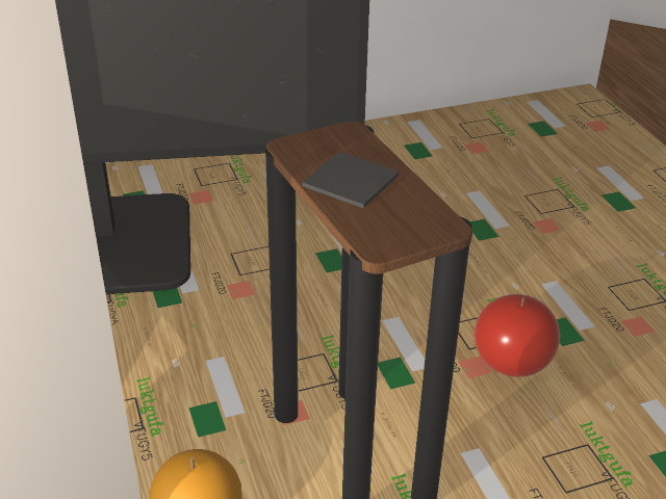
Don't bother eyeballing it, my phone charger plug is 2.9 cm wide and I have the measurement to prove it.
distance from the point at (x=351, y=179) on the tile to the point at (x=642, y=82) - 262.4 cm
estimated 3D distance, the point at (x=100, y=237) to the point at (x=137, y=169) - 15.4 cm
